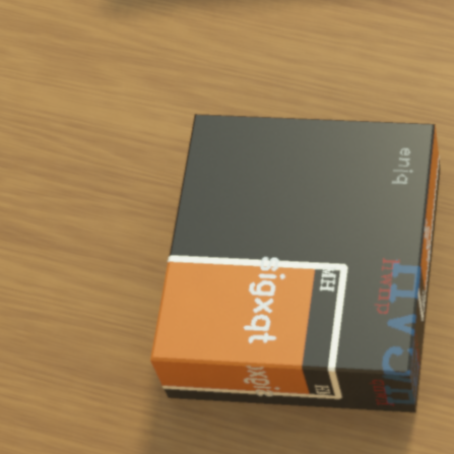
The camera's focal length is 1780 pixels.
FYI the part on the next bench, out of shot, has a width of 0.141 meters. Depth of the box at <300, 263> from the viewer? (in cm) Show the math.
Real size ≈ 7.4 cm
Opposite edges: (170, 253), (429, 268)
Size in pixels = √((429 − 170)² + (268 − 253)²) = 259 px
Distance from the camera = focal length × real size ÷ size in pixels = 1780 × 7.4 ÷ 259 = 50.9 cm
